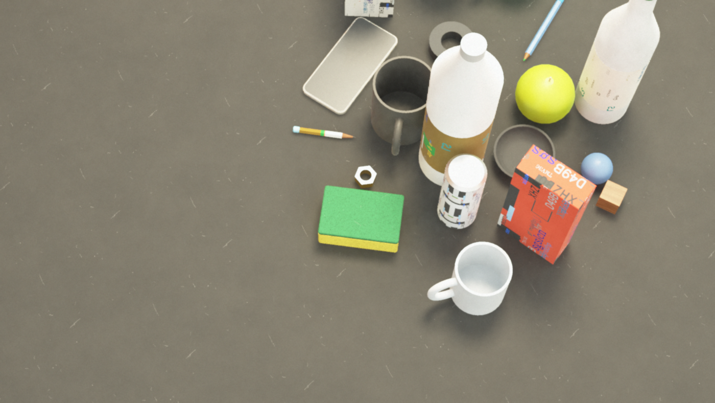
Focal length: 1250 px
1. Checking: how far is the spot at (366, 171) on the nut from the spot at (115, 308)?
~0.38 metres
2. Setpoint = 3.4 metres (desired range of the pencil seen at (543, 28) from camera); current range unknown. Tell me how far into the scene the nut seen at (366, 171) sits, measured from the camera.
~1.7 metres
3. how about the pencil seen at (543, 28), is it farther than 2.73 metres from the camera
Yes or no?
no
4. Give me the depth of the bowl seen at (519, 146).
~1.72 metres
